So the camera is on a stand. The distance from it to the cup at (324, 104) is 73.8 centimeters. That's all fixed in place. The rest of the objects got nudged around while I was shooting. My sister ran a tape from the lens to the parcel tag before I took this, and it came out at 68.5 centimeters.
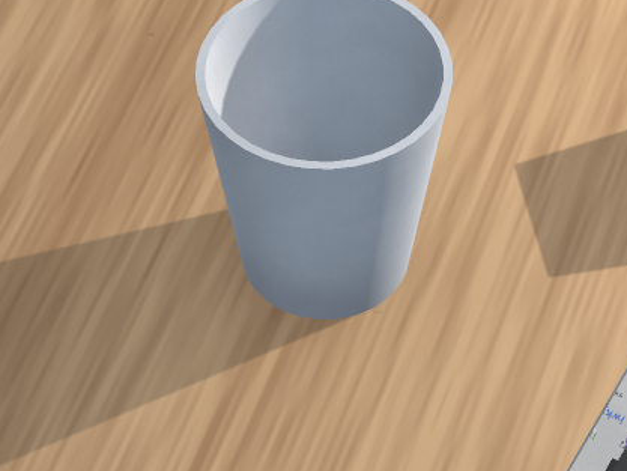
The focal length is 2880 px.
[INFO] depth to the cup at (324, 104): 73.8 centimeters
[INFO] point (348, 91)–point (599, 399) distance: 10.1 centimeters
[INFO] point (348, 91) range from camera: 73.4 centimeters
